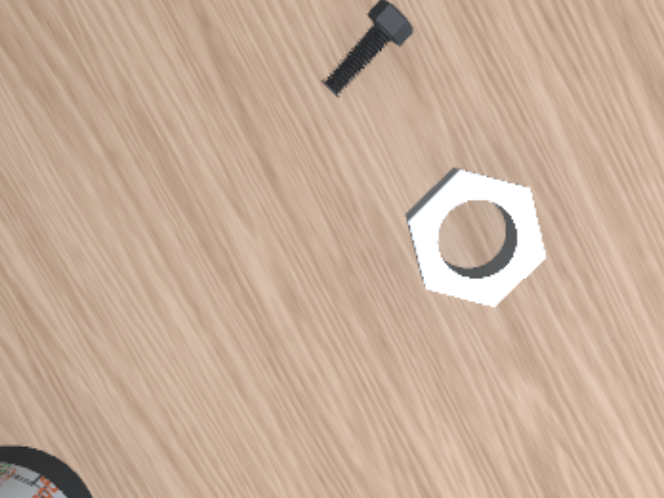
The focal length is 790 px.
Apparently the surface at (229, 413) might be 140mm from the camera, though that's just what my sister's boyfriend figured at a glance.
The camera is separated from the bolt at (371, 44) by 251mm.
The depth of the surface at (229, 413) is 279mm.
